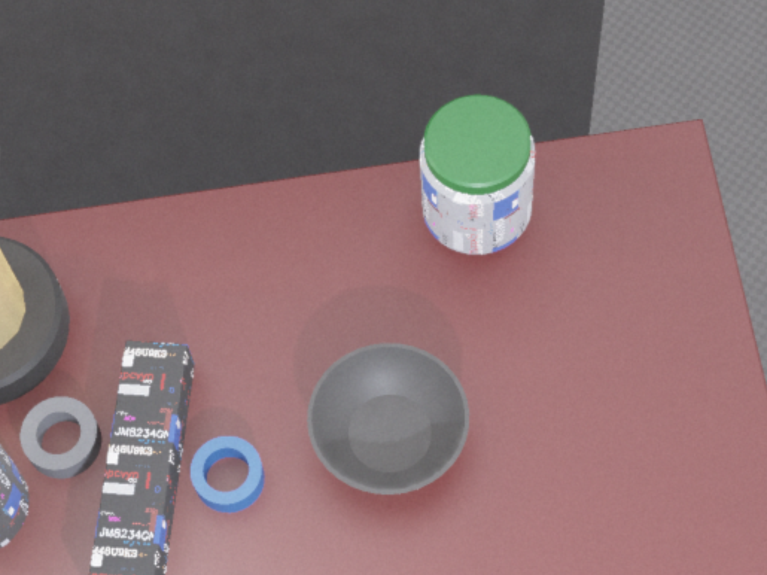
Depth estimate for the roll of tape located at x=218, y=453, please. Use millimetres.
1215
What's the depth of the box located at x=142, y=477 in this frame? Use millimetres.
1187
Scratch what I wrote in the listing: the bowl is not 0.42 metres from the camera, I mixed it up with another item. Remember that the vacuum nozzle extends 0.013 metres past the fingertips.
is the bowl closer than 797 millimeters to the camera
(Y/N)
N
